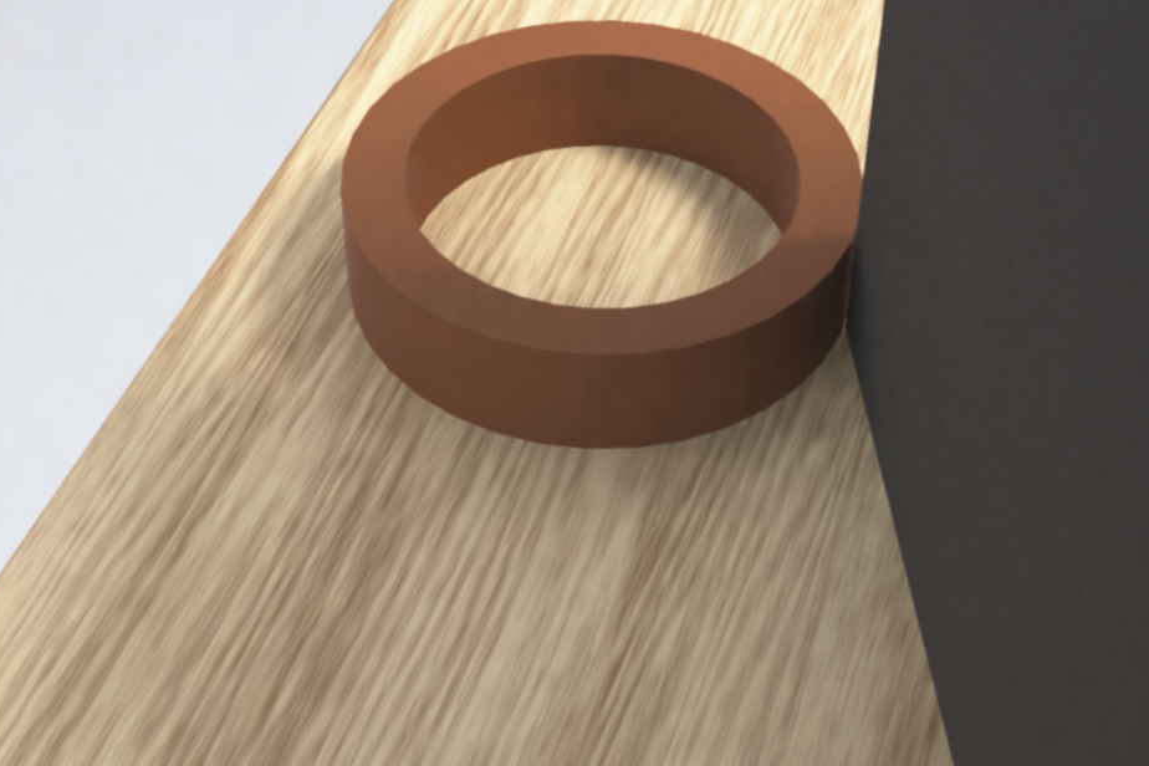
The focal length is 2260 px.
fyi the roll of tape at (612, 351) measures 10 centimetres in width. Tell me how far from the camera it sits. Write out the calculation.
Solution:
Physical size = 10.0 cm (given)
Edge pixels: (345, 234), (854, 234)
Size in the image = 854 - 345 = 509 px
Distance = focal length * physical size / size in the image = 2260 * 10.0 / 509 = 44.4 cm
